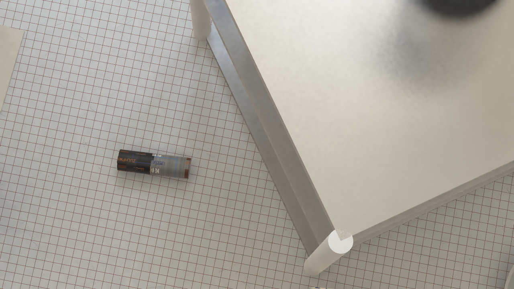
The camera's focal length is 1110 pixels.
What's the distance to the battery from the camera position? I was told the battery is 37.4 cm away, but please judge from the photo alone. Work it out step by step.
Real size ≈ 2.0 cm
Edge pixels: (152, 174), (155, 153)
Size in pixels = √((155 - 152)² + (174 - 153)²) = 21 px
Depth = focal length × real size / size in pixels = 1110 × 2.0 / 21 = 105.7 cm
